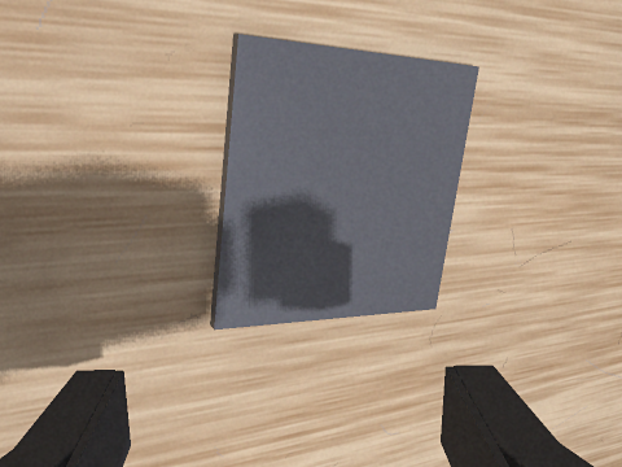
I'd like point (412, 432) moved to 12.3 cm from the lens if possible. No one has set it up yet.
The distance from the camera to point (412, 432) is 21.7 cm.
